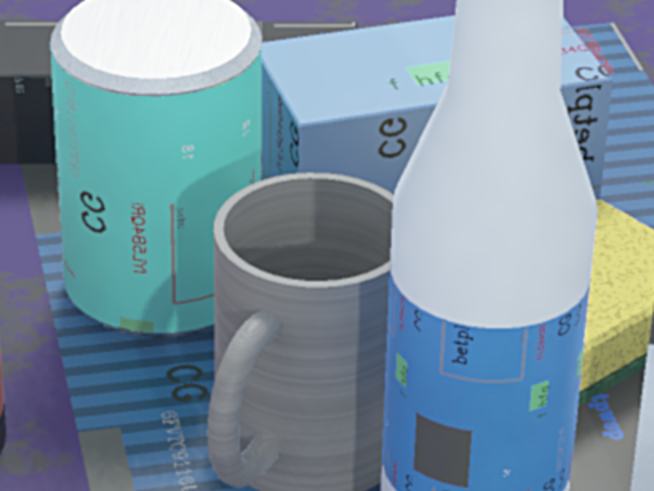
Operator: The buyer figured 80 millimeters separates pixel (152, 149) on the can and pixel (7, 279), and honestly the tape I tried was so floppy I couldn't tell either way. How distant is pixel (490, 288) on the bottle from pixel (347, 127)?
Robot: around 203 millimeters
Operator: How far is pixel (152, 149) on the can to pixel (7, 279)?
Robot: around 110 millimeters
